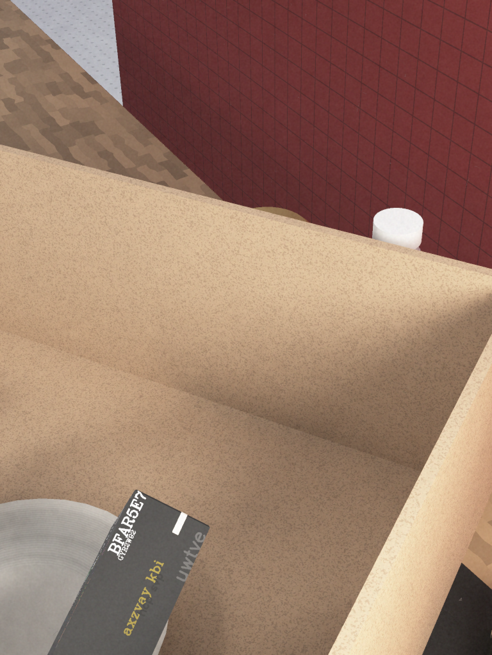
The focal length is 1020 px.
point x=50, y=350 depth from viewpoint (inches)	30.7
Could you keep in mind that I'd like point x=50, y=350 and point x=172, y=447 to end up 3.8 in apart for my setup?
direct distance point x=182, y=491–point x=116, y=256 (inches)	6.5
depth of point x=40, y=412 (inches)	28.5
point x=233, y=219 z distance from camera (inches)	24.5
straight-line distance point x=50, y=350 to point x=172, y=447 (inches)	5.7
